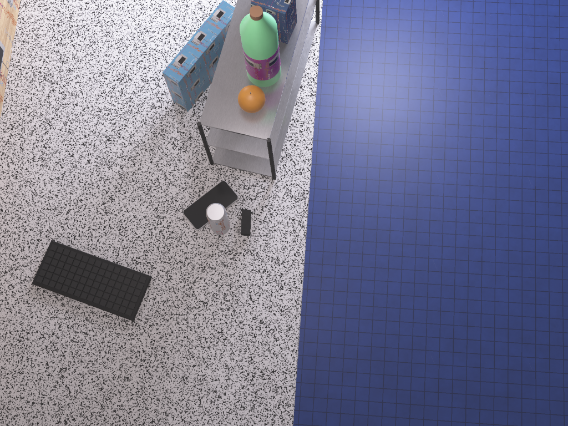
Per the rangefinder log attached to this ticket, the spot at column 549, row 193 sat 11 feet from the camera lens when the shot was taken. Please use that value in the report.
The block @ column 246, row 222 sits 9 feet from the camera.
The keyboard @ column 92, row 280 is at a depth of 8 feet.
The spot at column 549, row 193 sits 11 feet from the camera.
